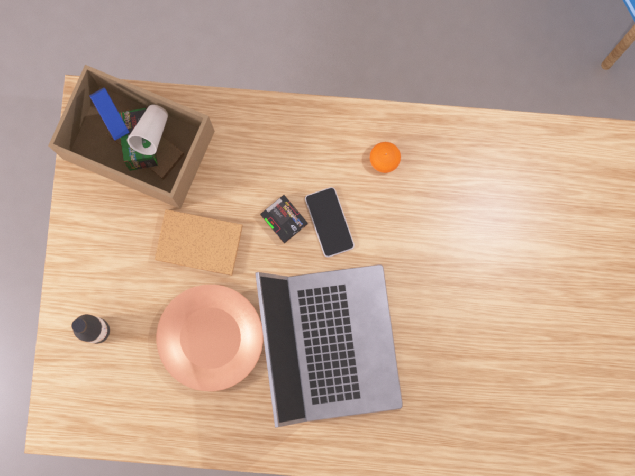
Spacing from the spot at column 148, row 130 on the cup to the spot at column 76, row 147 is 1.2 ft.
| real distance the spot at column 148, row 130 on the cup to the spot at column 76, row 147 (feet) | 1.2 |
